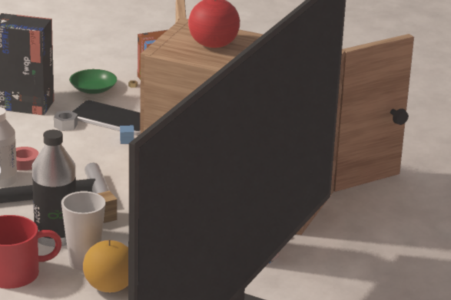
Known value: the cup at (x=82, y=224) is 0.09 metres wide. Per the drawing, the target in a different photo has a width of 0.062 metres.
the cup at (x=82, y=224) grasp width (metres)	0.09
